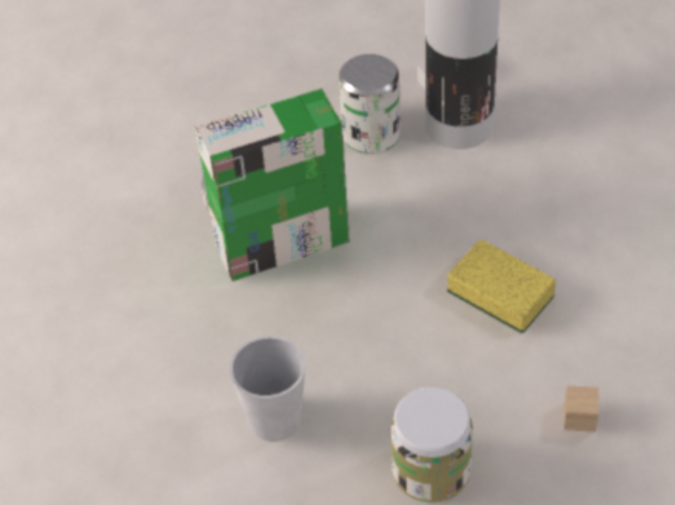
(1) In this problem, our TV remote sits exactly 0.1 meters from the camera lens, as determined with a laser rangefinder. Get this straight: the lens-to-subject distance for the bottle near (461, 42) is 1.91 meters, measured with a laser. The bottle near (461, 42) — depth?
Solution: 1.91 meters
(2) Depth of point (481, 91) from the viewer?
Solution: 1.99 meters
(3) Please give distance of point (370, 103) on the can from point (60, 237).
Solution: 0.47 meters
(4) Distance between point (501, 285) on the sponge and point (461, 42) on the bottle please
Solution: 0.34 meters
